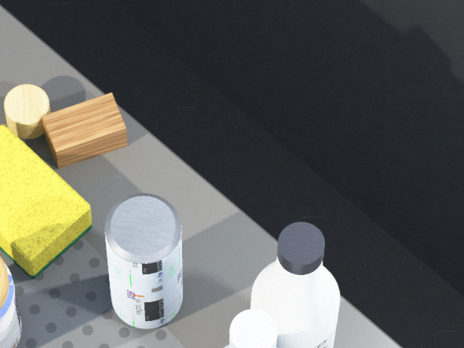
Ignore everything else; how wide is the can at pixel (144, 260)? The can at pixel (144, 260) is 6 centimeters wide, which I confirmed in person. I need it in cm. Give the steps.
Physical span ~ 6.0 cm (from the question)
No estimate is needed, so the answer is 6.0 cm.
